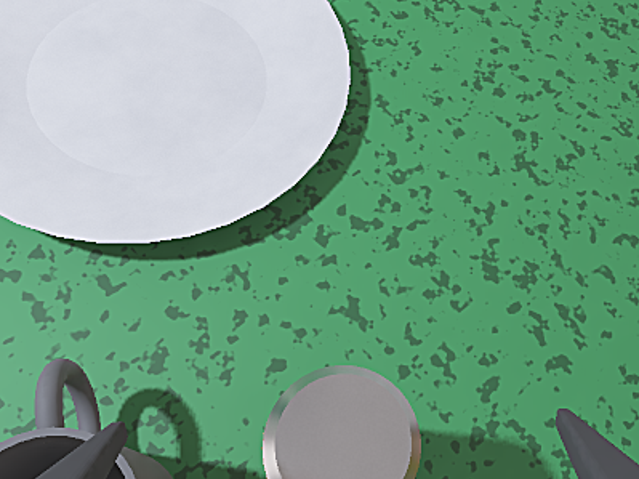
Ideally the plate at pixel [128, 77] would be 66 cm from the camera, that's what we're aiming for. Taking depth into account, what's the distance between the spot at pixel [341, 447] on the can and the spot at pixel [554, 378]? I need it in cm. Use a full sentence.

The 3D distance between the spot at pixel [341, 447] on the can and the spot at pixel [554, 378] comes to 20 cm.

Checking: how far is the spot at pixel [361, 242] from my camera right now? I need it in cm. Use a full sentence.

The camera sees the spot at pixel [361, 242] at a depth of 37 cm.

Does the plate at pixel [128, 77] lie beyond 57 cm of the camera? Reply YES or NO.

NO.

